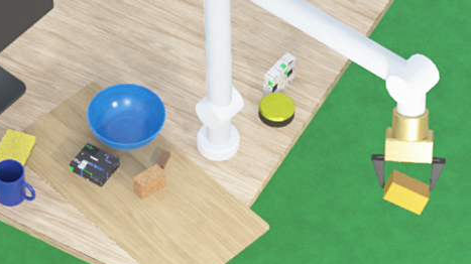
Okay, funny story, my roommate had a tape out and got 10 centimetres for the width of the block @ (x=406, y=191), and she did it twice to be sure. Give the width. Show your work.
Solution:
Actual size = 10.0 cm (given)
So the width is 10.0 cm.
